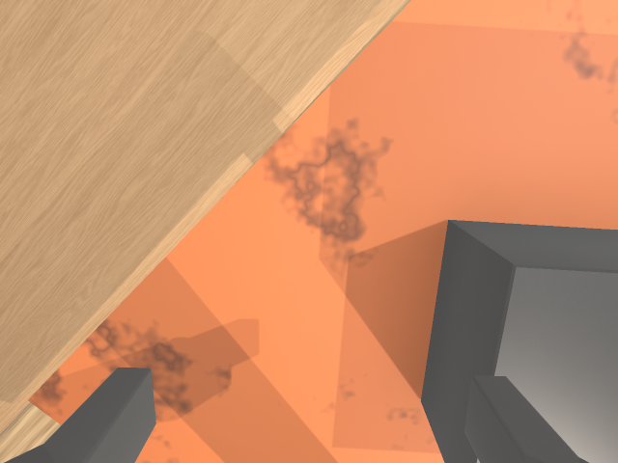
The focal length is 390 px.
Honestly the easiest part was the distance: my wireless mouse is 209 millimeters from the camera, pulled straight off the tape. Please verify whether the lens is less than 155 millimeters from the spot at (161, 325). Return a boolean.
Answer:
false
